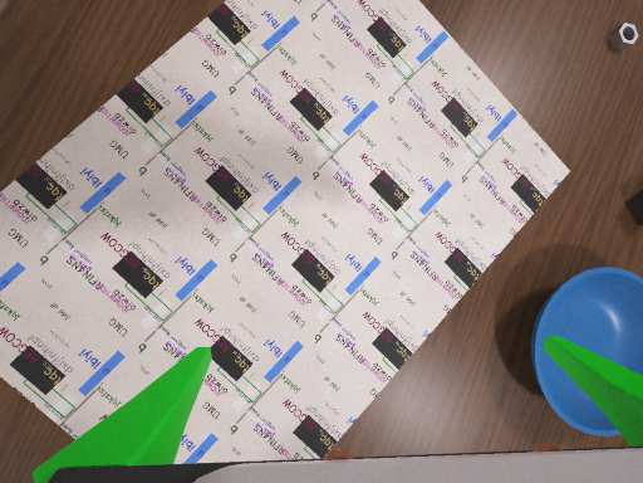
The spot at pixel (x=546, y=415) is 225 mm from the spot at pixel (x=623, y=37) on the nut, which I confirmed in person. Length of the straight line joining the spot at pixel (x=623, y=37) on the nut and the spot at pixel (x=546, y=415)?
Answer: The stated value is 225 mm.
